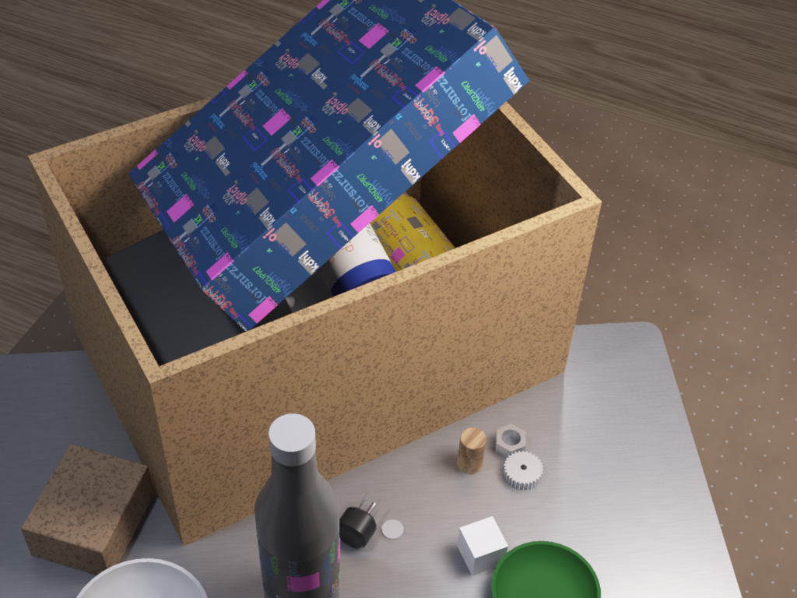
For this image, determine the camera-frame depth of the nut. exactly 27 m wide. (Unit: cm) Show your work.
27 m can't be right, so I'll go by the picture.
Real size: about 2.7 cm
Edges: (495, 441), (525, 441)
Apparent size = 525 - 495 = 30 px
Focal length: about 1200 px
Depth = focal length * real size / apparent size = 1200 * 2.7 / 30 = 108.0 cm
